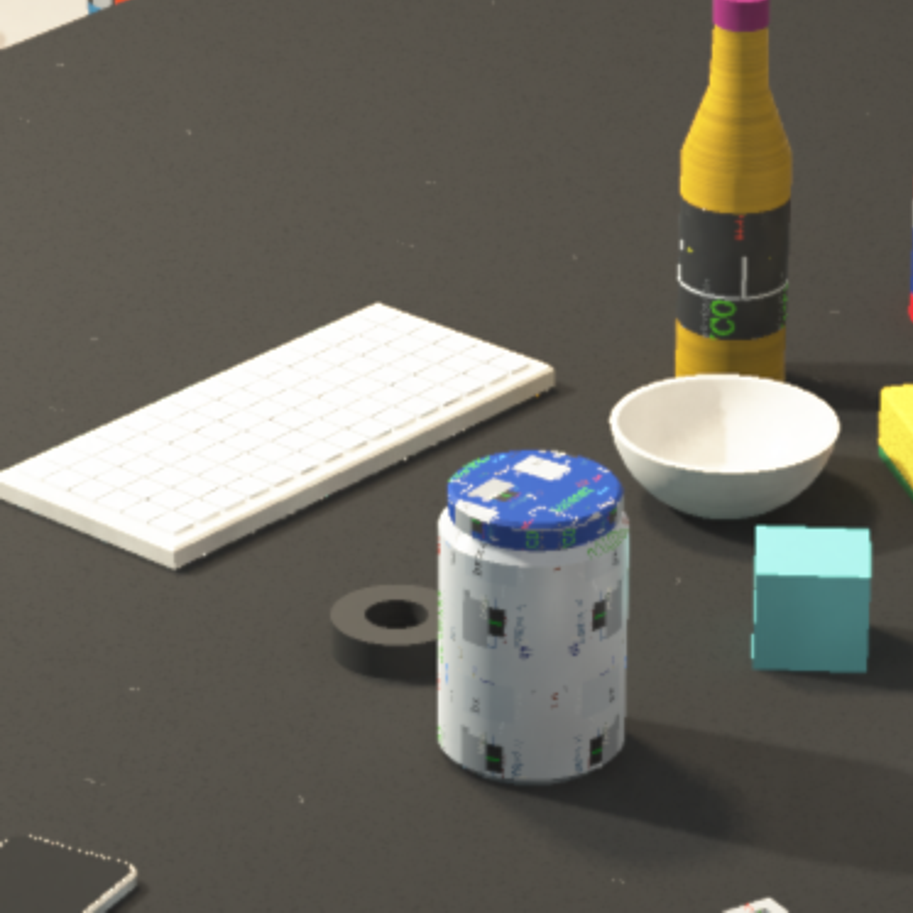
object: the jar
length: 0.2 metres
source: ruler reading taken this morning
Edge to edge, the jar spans 0.11 metres.
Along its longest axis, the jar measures 0.2 metres.
